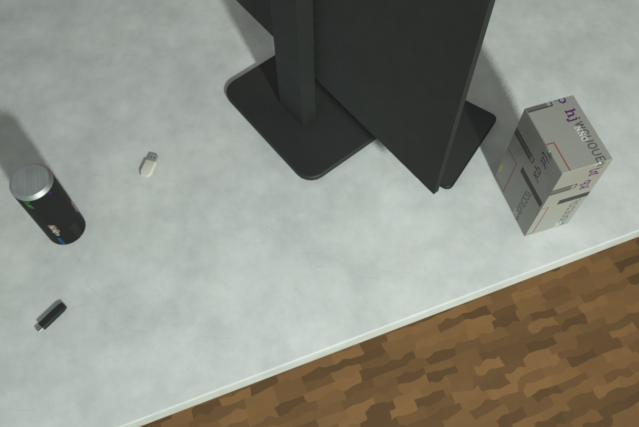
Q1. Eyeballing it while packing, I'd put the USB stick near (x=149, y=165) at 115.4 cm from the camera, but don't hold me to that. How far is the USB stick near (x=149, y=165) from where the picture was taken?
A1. about 97.3 cm

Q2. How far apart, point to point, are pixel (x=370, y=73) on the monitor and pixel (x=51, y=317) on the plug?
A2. about 51.1 cm

